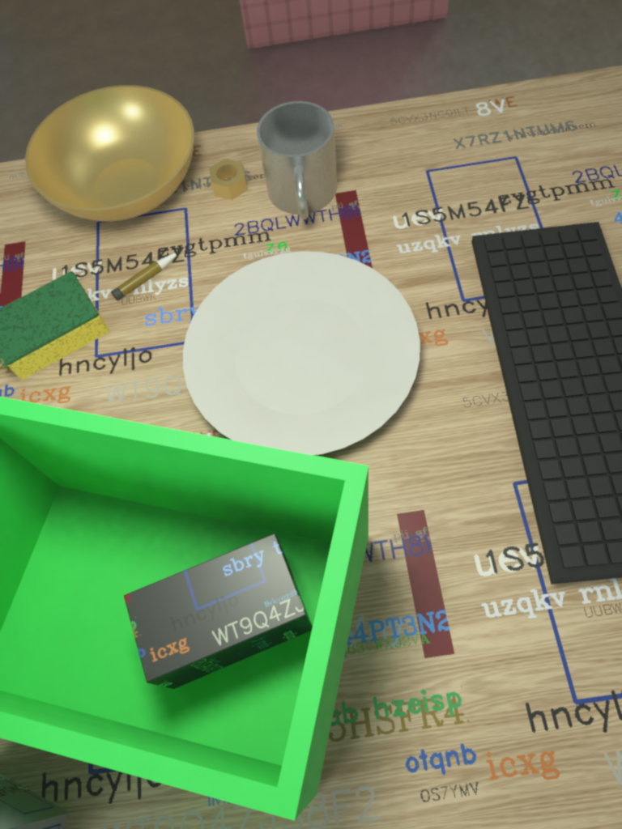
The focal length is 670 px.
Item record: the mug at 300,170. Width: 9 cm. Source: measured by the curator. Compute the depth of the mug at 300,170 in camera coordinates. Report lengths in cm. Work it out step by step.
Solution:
Physical span = 9.0 cm, as given
Endpoints: (263, 166), (334, 154)
Apparent span = √((334 - 263)² + (166 - 154)²) = 72 px
Distance from the camera = focal length · physical span / apparent span = 670 · 9.0 / 72 = 83.8 cm
